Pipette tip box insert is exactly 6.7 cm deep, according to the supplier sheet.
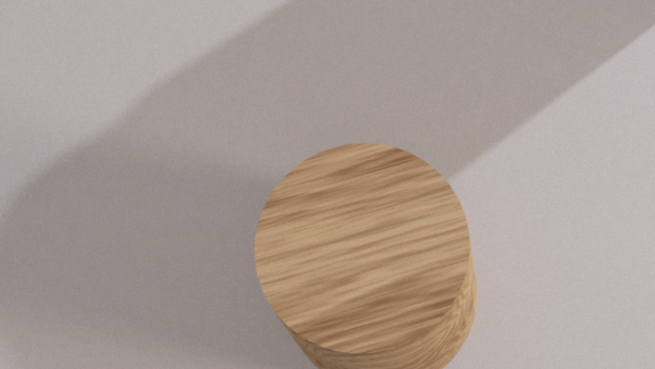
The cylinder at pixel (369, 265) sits 39.7 cm from the camera.
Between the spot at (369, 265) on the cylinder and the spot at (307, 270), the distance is 1.5 cm.
